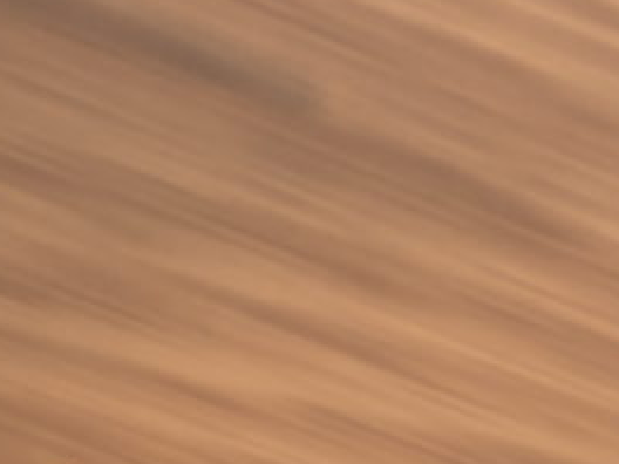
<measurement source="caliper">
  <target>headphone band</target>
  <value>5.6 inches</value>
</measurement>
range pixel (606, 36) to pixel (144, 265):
4.2 inches.
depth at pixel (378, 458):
11 inches.
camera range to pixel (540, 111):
9.8 inches.
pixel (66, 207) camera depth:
10.4 inches.
